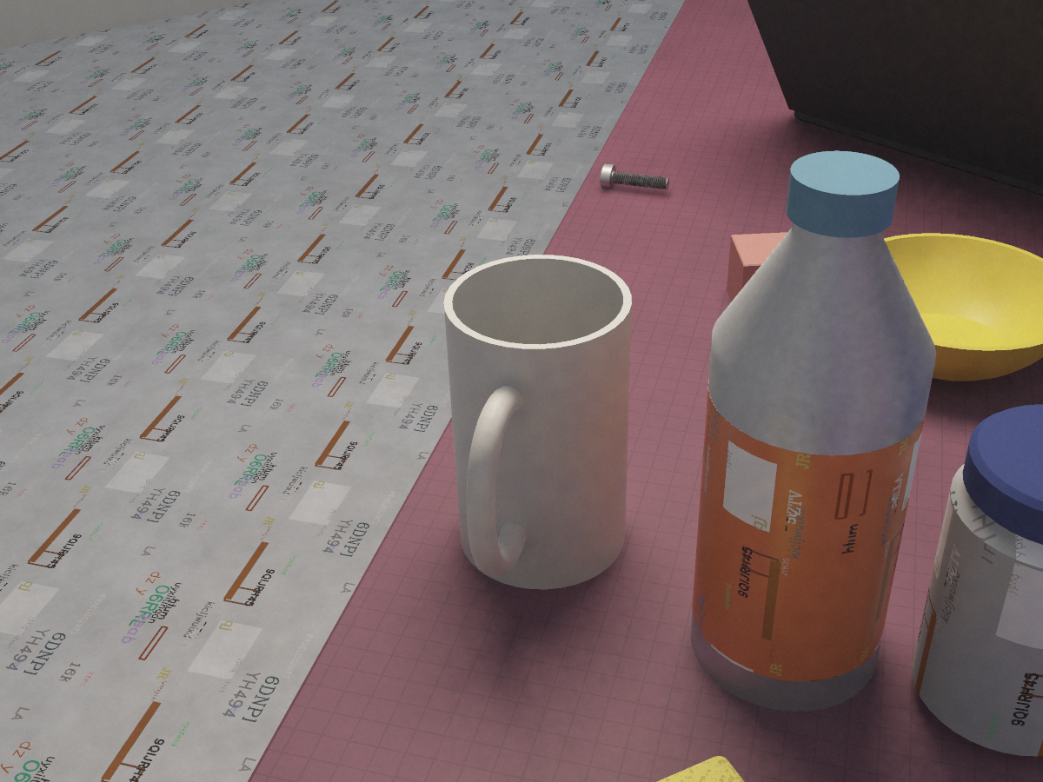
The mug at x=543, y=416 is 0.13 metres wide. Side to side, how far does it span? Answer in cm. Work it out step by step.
Physical size = 13.0 cm (your figure)
Answer: 13.0 cm
